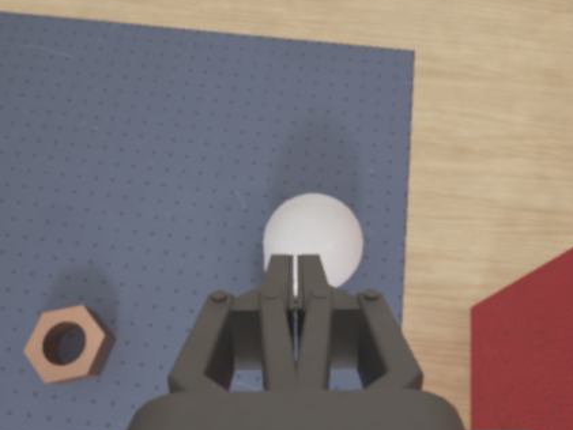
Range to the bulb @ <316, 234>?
26.5 cm
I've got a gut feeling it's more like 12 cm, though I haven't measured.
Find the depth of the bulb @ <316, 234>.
26.5 cm
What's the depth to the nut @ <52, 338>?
29.6 cm
